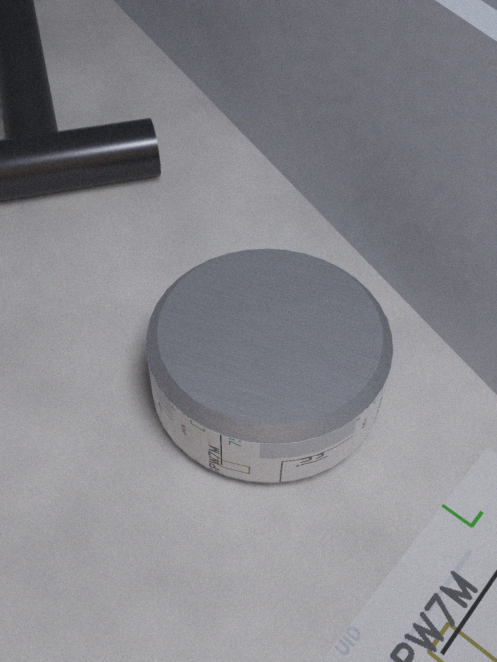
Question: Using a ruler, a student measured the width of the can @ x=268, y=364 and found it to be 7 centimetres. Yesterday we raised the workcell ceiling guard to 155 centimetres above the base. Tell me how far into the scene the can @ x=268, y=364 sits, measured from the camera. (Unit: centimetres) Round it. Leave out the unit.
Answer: 21

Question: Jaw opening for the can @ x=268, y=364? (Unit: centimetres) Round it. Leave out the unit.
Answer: 7

